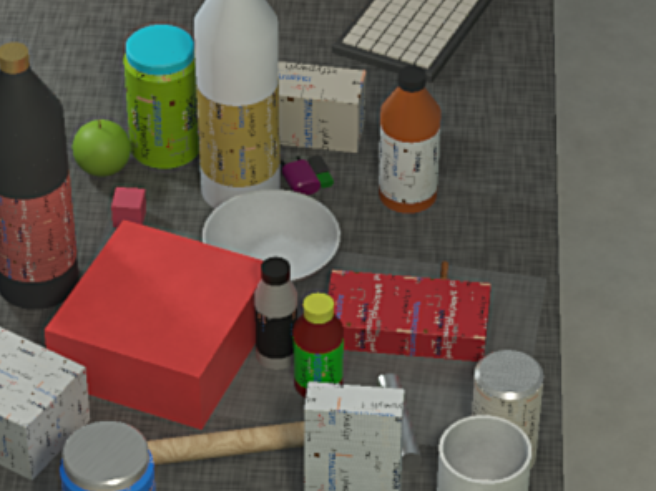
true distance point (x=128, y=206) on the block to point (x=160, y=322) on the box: 0.24 metres
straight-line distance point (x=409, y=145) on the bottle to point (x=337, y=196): 0.13 metres
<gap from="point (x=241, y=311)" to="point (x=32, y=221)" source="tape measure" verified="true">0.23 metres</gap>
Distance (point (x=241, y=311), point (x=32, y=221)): 0.23 metres
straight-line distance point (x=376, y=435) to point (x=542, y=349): 0.33 metres
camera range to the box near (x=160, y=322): 2.35 metres
